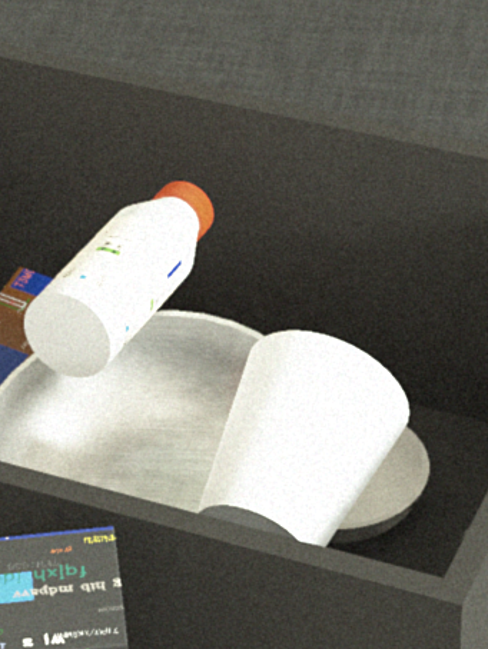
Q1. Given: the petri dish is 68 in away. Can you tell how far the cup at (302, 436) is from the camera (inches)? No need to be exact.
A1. 45

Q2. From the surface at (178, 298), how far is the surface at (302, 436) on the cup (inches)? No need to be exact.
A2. 12

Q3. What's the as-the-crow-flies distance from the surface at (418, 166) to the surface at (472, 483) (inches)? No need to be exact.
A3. 7

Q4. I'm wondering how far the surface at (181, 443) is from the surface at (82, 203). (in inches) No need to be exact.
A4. 7

